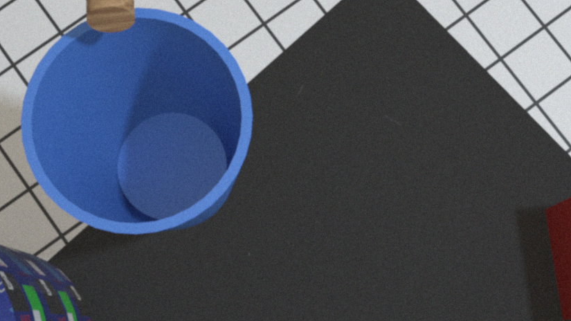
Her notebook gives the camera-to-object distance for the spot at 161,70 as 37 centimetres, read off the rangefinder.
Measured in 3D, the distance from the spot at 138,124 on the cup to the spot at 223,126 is 4 centimetres.
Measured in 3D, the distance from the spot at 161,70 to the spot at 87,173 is 5 centimetres.
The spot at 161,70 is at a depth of 37 centimetres.
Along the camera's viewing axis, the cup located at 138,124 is 41 centimetres out.
